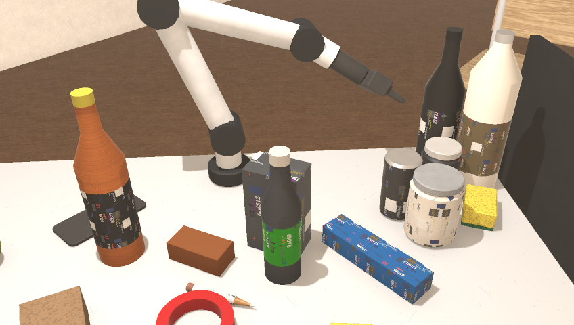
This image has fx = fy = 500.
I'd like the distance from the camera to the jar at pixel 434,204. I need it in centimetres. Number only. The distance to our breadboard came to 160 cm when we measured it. 80.9
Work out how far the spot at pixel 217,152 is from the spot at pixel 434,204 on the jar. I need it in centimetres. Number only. 42.1
